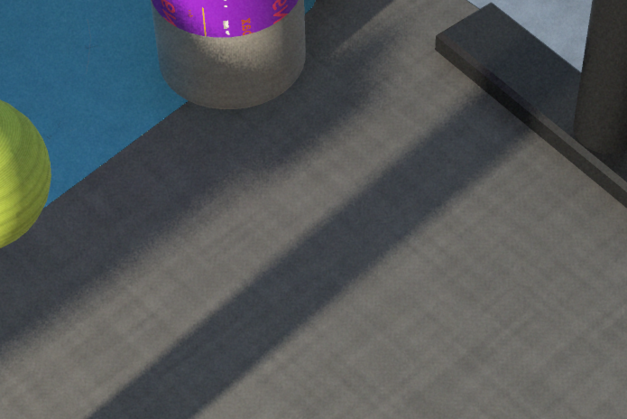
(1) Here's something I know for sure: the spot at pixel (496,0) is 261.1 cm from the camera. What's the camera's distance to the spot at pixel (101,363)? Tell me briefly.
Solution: Depth: 75.3 cm.
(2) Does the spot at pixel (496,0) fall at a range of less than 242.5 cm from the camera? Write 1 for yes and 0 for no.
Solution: 0
